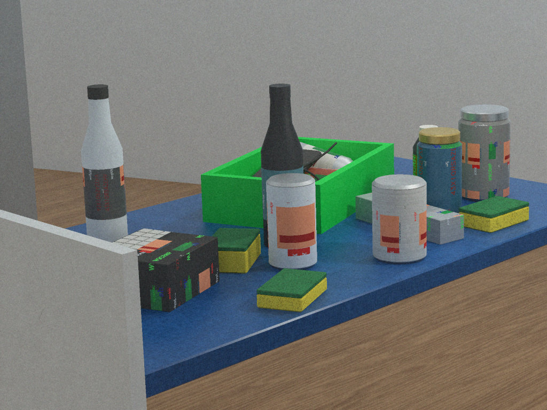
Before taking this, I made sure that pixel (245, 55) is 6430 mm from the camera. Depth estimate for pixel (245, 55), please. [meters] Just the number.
6.43
